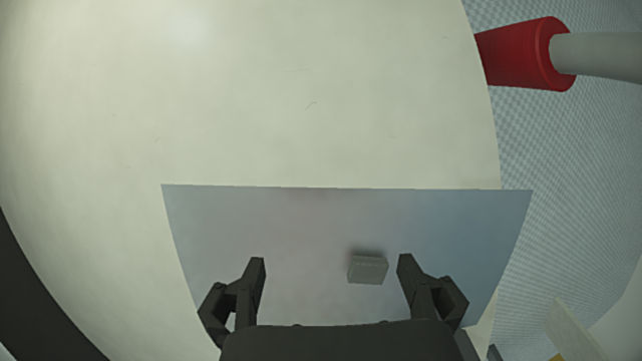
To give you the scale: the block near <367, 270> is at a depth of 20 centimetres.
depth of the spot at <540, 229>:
100.7 centimetres
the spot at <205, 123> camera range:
17.1 centimetres
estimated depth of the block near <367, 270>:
20 centimetres
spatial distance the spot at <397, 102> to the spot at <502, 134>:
95.8 centimetres
